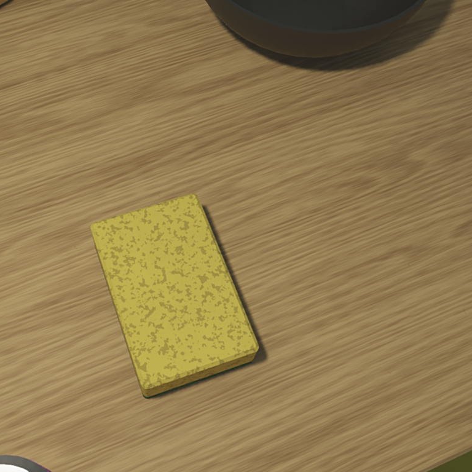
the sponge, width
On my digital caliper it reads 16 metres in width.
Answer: About 0.071 metres, going by the photo. Is 16 metres a typo?
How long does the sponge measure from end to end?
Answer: 0.111 metres
